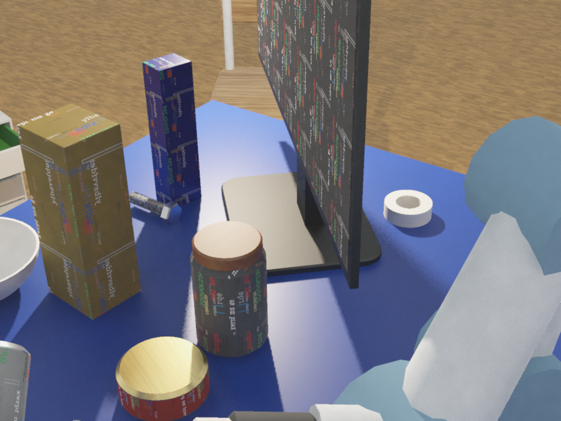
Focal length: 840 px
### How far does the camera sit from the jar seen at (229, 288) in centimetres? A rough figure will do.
78 cm

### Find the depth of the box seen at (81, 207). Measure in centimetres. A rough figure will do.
82 cm

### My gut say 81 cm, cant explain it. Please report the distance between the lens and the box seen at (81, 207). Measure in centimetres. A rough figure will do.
82 cm

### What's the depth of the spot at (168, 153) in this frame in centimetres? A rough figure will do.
103 cm

